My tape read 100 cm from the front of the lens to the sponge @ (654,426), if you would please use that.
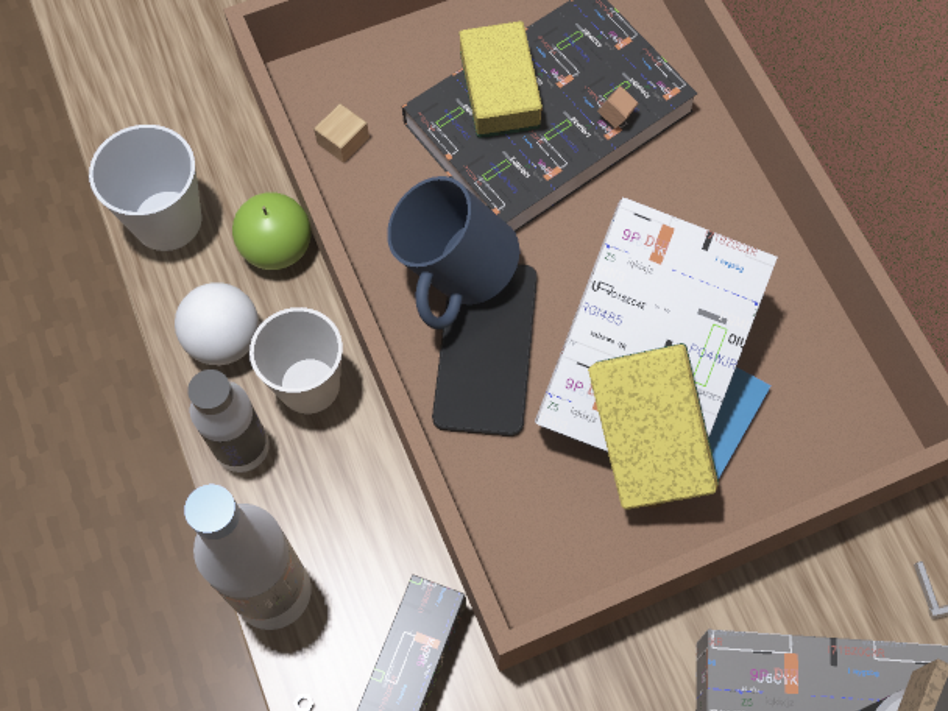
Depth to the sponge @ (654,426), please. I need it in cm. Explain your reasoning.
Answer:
Depth = 100.0 cm (your figure)
There's nothing to calculate: the depth is 100.0 cm.
